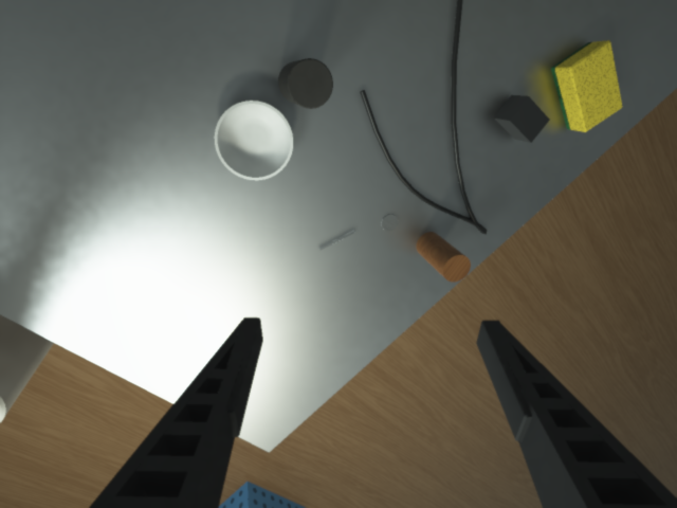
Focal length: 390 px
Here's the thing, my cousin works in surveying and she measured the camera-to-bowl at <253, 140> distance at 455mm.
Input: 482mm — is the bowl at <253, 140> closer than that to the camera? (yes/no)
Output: Yes.
